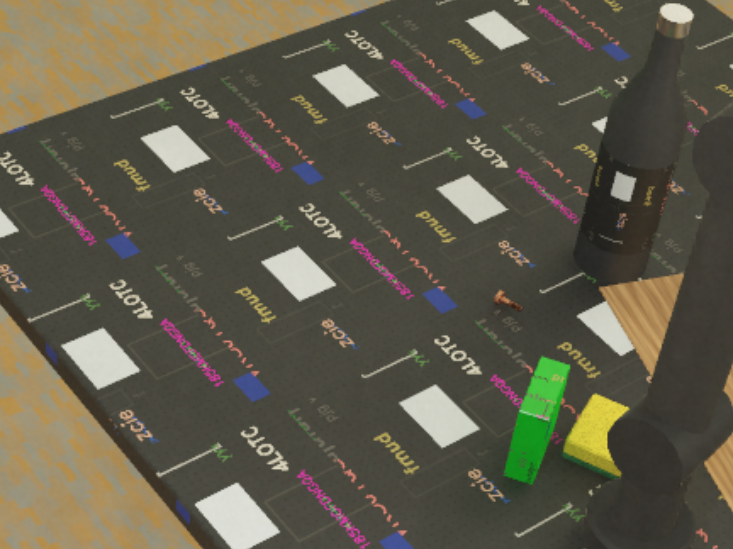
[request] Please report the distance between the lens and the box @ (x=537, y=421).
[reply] 1.5 meters
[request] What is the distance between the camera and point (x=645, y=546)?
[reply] 1.4 meters
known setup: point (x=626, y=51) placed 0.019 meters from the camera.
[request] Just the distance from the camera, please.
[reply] I think there's been a mix-up: it looks like 2 meters, not 0.019 meters.
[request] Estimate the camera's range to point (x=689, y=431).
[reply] 1.4 meters
